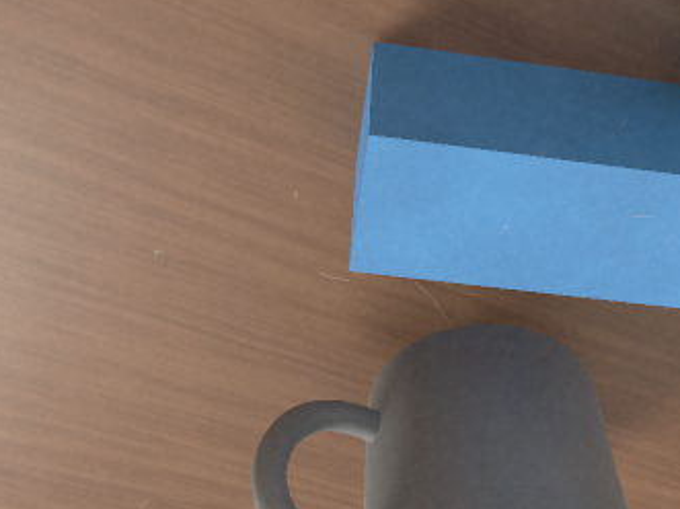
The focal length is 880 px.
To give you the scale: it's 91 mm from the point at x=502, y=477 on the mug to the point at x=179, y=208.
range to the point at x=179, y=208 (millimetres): 200
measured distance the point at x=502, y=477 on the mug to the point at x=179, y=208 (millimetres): 91
